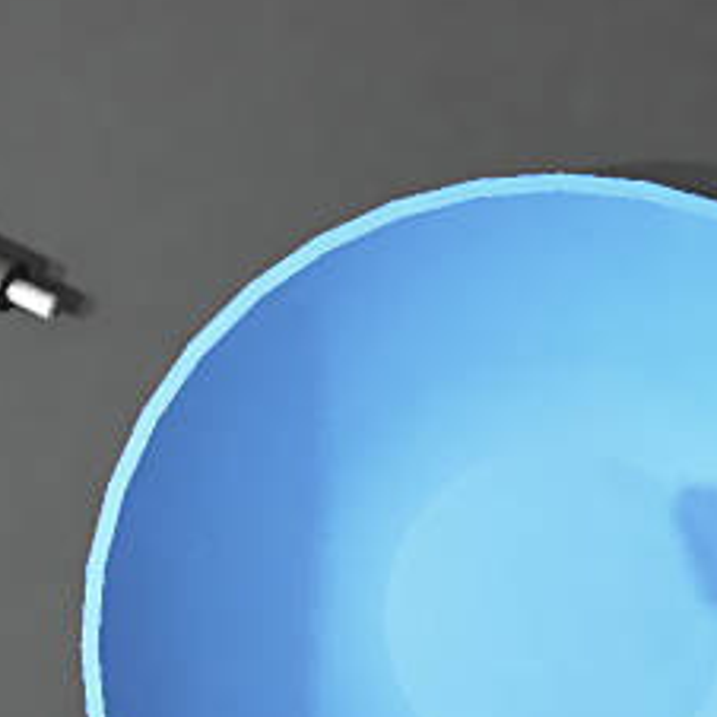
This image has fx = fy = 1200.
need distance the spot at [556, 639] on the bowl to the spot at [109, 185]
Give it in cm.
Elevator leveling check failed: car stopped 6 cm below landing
About 14 cm.
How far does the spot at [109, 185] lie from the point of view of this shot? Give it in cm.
About 27.8 cm.
